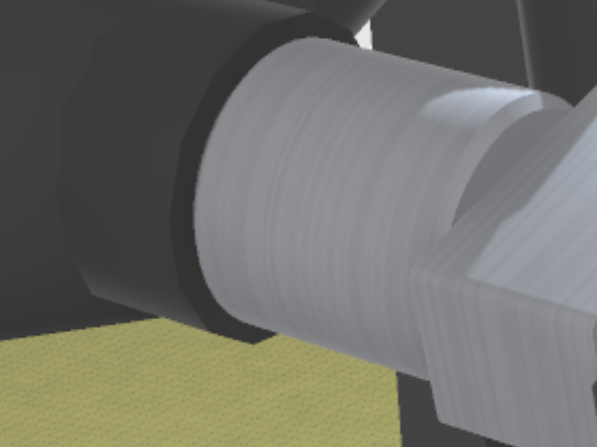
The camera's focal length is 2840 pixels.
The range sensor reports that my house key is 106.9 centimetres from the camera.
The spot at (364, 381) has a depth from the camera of 440.9 centimetres.
